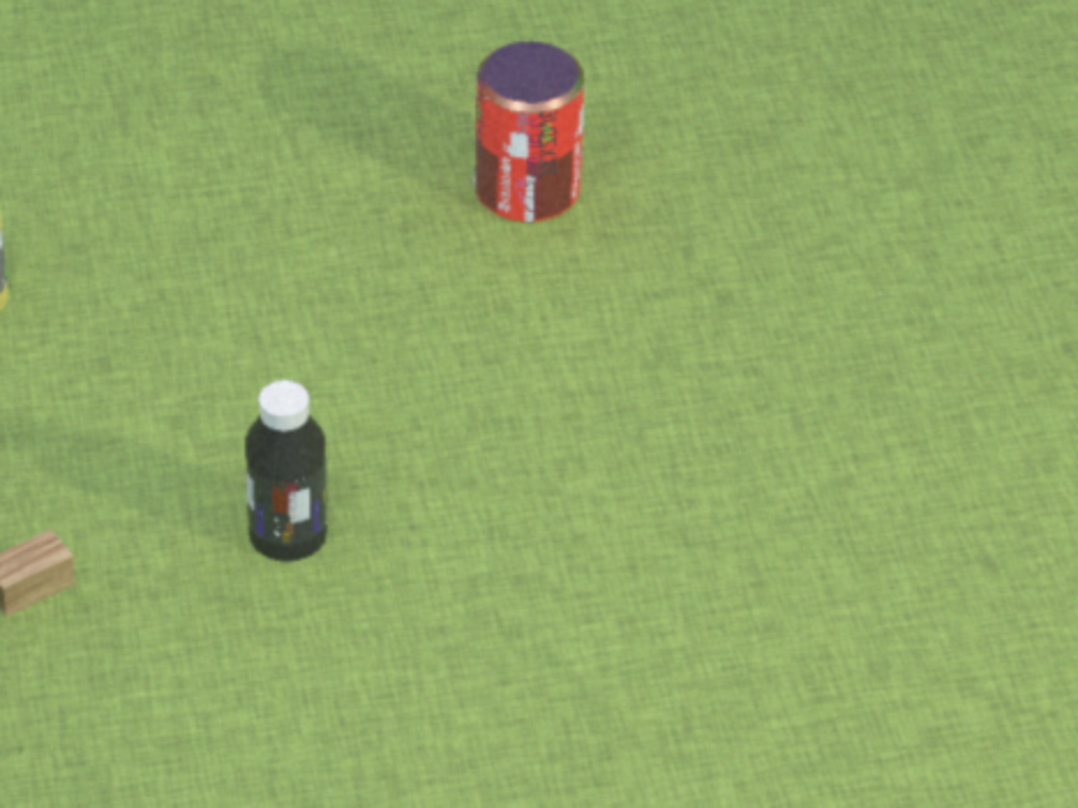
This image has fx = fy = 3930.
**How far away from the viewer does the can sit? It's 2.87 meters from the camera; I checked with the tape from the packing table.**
That's given as 2.87 meters.

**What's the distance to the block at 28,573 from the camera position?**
Depth: 2.65 meters.

